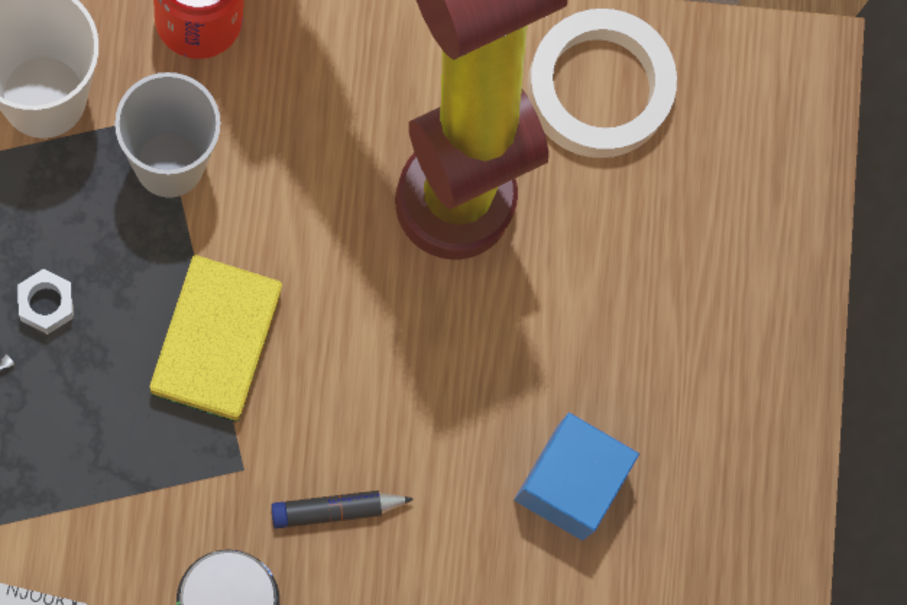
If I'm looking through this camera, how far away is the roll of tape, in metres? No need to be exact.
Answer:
1.7m
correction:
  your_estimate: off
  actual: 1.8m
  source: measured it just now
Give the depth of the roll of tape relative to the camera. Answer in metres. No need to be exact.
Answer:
1.8m
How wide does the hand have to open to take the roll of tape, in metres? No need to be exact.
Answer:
0.1m
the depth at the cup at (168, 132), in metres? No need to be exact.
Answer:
1.8m
